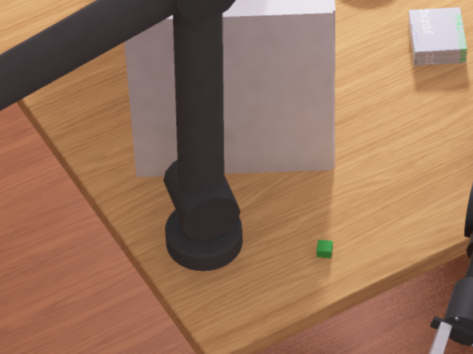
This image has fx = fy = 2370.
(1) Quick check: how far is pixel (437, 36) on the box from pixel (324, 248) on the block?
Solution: Approximately 0.42 m
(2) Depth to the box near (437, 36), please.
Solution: Approximately 3.4 m
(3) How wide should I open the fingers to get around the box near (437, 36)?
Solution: Approximately 0.08 m
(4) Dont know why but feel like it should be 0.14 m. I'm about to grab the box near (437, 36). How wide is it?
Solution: Approximately 0.08 m
